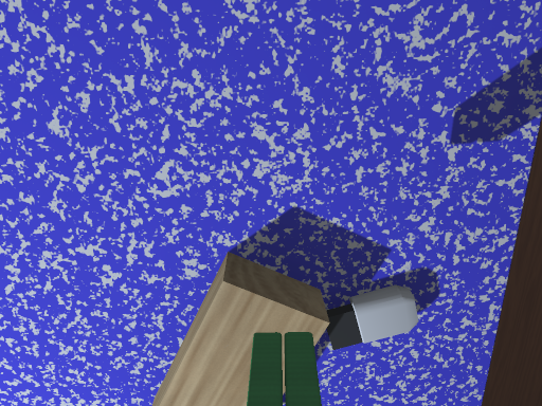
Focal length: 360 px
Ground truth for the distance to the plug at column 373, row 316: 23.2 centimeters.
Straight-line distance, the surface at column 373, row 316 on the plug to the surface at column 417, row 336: 5.4 centimeters.
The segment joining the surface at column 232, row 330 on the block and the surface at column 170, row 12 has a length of 17.6 centimeters.
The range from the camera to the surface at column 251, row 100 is 19.9 centimeters.
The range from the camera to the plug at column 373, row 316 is 23.2 centimeters.
